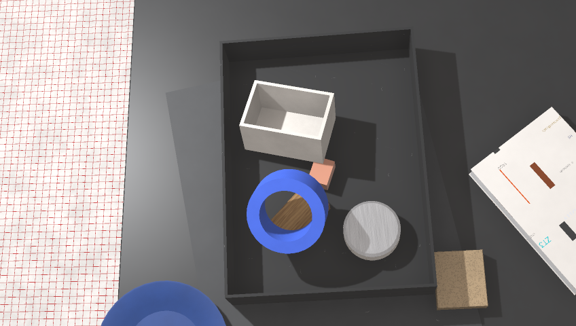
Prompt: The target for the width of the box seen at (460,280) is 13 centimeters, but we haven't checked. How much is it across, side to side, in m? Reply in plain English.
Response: Somewhere near 0.07 metres.

